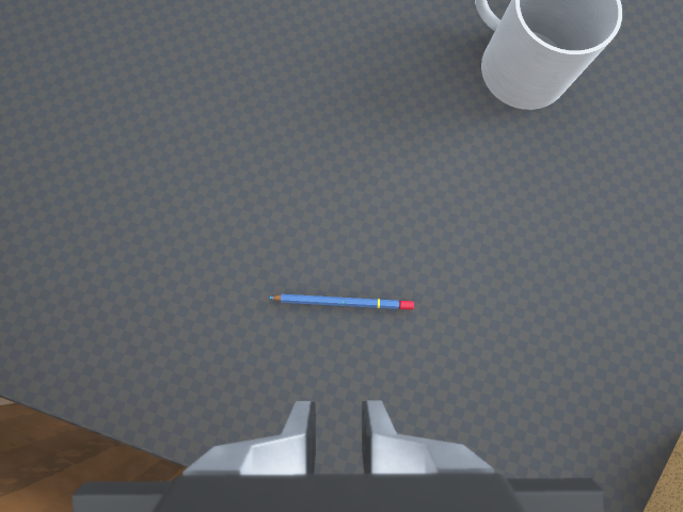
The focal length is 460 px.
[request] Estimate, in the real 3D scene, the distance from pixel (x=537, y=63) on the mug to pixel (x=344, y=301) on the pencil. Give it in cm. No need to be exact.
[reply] 24 centimetres
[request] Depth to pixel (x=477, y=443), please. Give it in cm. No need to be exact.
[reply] 36 centimetres
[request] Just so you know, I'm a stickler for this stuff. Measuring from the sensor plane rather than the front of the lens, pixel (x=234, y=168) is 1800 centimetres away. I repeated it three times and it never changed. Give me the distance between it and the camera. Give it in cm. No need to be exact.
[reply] That 1800 centimetres doesn't fit this picture. I'd estimate 40 centimetres.
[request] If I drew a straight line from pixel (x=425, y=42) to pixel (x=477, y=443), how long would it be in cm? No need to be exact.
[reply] 35 centimetres
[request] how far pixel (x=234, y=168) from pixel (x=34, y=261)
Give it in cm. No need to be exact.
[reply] 18 centimetres
